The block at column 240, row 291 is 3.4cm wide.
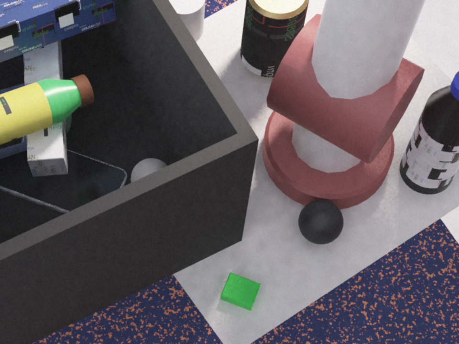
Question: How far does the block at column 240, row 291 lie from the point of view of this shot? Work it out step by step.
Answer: Physical size ~ 3.4 cm (from the question)
Endpoints: (224, 285), (256, 297)
Size in pixels = sqrt((256 - 224)**2 + (297 - 285)**2) = 34 px
Focal length ~ 1040 px
Distance = focal length * physical size / size in pixels = 1040 * 3.4 / 34 = 104.0 cm
